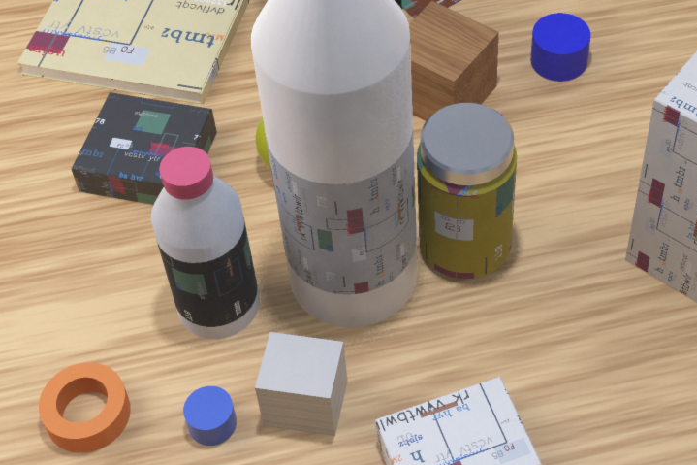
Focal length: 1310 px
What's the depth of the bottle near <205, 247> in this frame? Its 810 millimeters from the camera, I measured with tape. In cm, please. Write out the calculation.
Depth = 81.0 cm, as given
Answer: 81.0 cm
